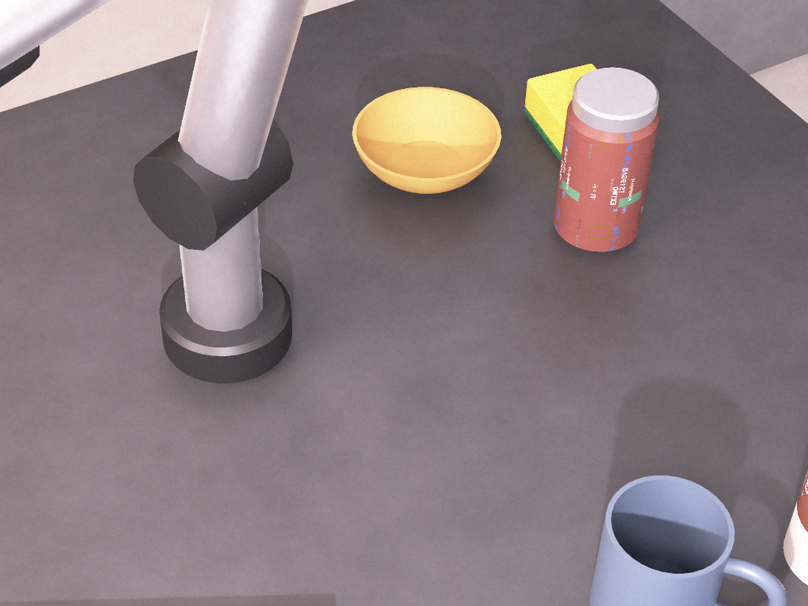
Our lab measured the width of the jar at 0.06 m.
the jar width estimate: 0.06 m
